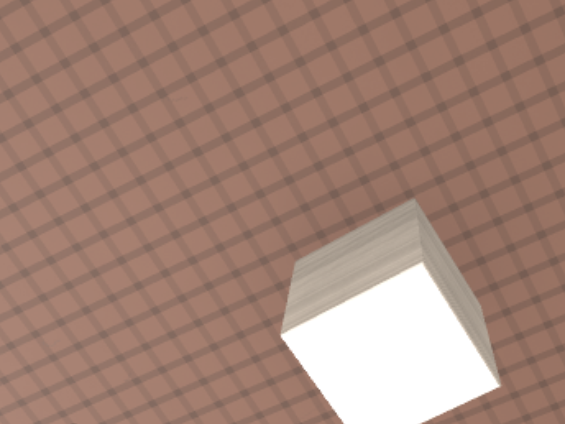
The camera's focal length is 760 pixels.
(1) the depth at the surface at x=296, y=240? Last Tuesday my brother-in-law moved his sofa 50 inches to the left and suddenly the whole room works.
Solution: I'd say 10 inches.
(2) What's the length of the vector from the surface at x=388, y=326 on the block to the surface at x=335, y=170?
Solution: Around 2 inches, point to point.
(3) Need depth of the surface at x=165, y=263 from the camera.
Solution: It's 10 inches away.
